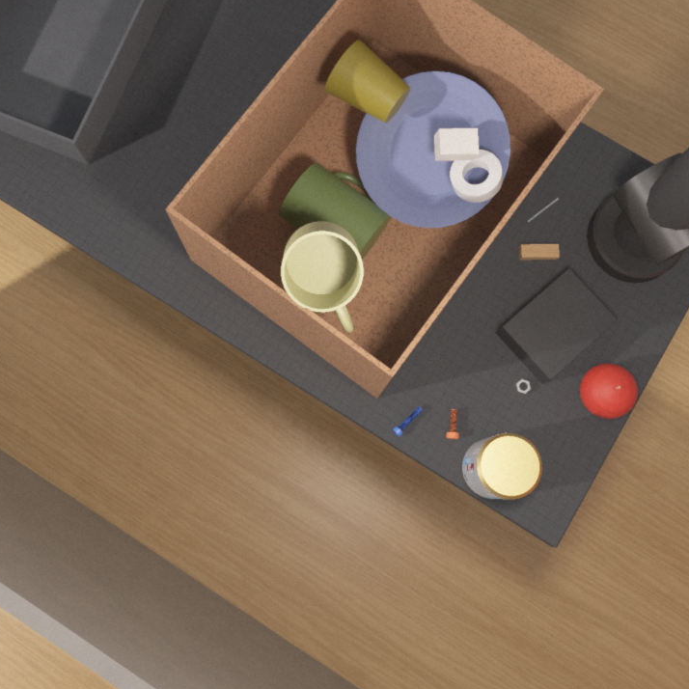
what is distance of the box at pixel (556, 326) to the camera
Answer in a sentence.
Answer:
Relative to the camera, the box at pixel (556, 326) sits at a depth of 114.5 cm.
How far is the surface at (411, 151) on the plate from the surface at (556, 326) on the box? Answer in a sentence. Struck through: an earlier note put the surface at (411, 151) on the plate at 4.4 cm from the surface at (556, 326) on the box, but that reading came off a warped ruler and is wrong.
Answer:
Taking depth into account, the surface at (411, 151) on the plate and the surface at (556, 326) on the box are 28.1 cm apart.
